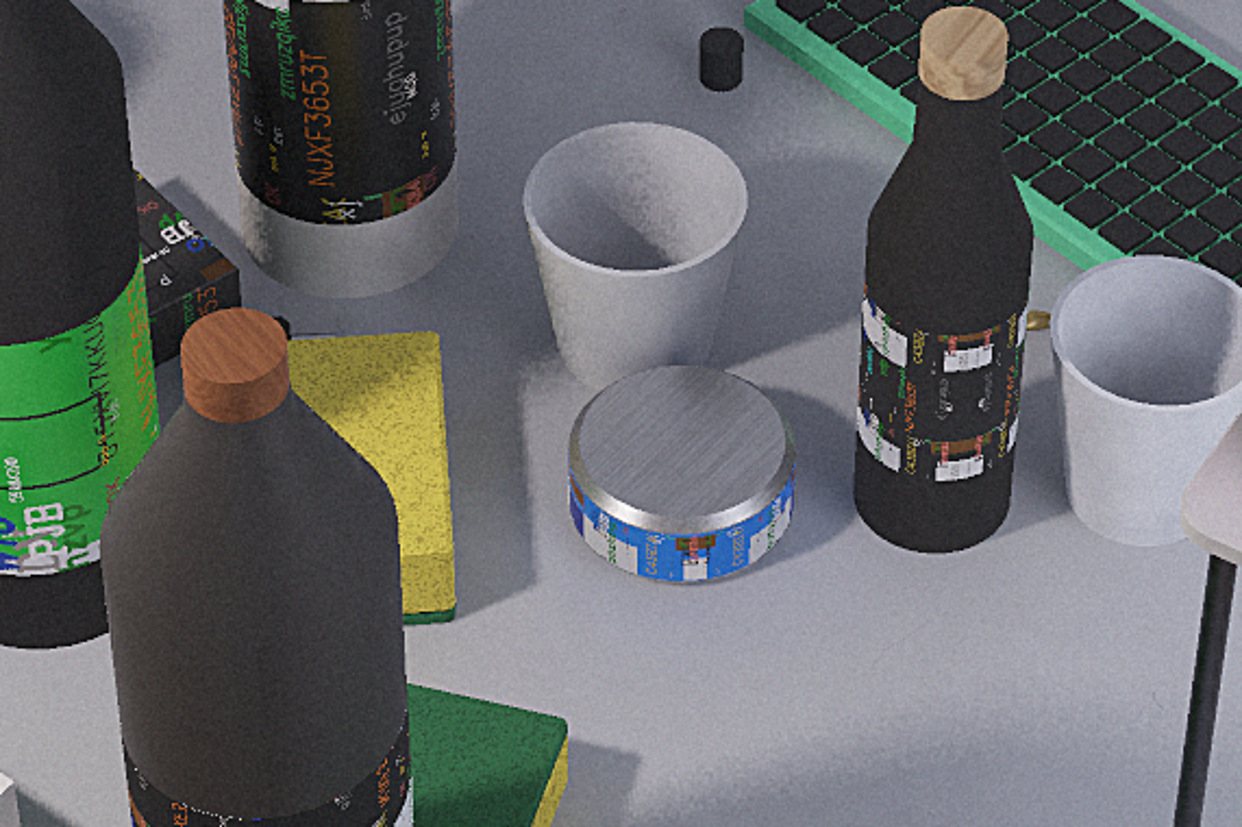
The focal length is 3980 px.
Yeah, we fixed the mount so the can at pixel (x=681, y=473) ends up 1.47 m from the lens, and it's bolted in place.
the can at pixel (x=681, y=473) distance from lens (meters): 1.47
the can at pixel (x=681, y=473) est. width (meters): 0.08
